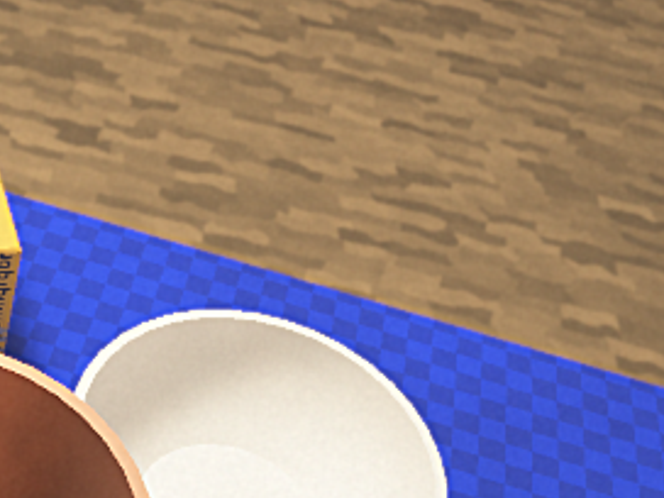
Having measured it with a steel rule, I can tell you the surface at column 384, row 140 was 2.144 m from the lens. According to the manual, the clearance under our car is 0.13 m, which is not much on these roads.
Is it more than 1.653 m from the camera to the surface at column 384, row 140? yes
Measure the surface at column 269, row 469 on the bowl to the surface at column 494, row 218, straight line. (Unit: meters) 1.712 m
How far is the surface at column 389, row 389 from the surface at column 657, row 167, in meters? 2.019 m
